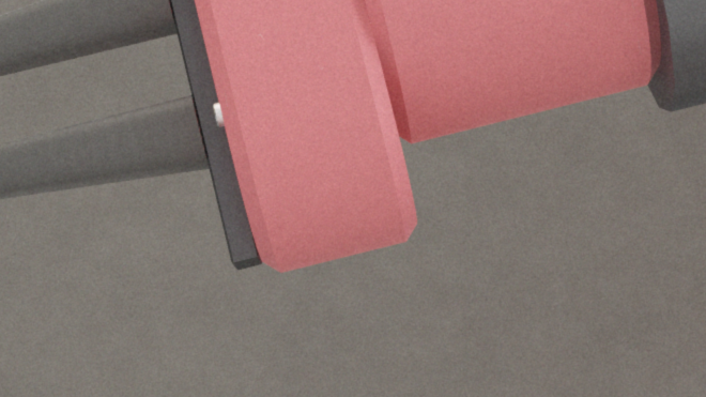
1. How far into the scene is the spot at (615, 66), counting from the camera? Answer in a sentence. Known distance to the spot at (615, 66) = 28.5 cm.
You said it's 28.5 cm.
